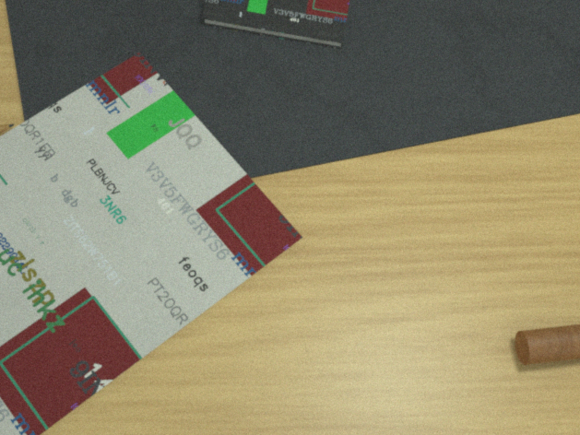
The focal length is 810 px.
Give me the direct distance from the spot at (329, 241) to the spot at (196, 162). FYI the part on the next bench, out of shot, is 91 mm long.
121 mm.
